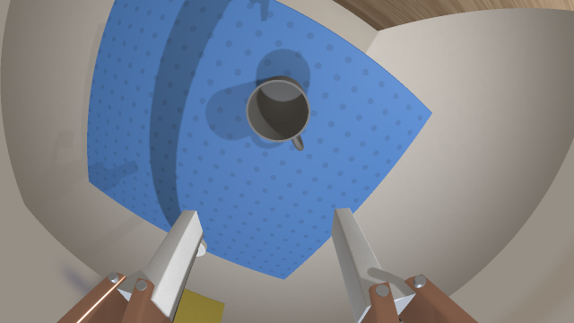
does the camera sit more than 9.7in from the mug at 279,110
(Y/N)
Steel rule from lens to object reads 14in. Y
